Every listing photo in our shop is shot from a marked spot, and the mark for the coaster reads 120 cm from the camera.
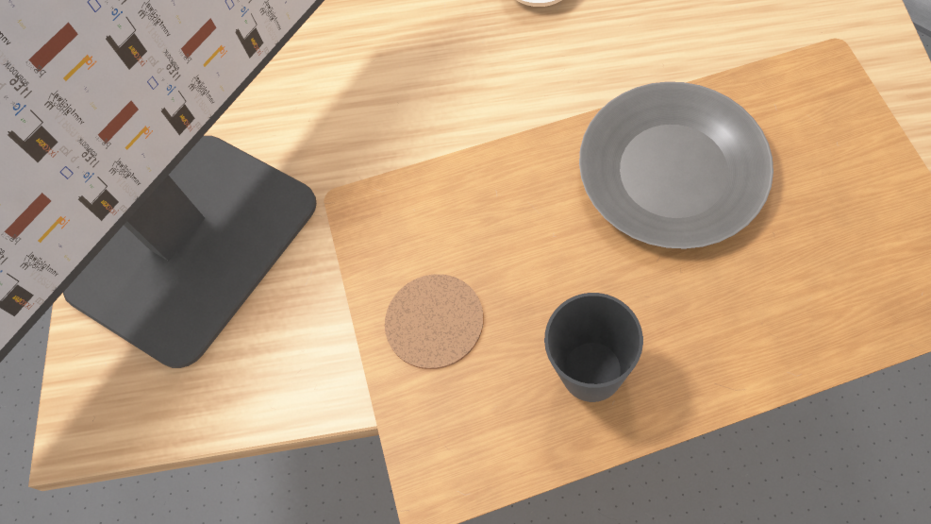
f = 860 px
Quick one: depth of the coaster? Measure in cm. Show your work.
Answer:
Depth ≈ 120.0 cm (as stated)
There's nothing to calculate: the depth is 120.0 cm.
